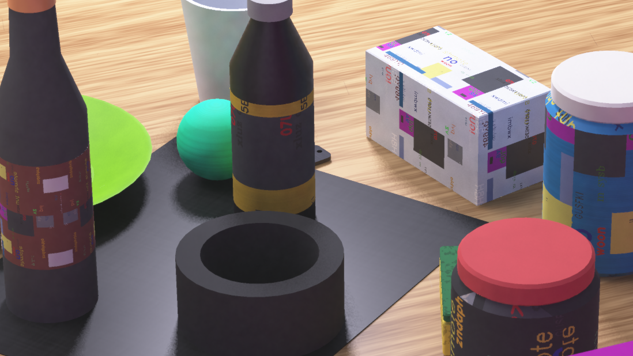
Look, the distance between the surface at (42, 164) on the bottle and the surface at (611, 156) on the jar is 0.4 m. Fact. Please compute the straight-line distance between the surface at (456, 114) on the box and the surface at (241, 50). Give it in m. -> ~0.2 m.
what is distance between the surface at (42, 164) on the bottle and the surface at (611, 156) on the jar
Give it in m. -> 0.4 m.
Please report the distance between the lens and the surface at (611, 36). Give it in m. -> ~2.4 m.
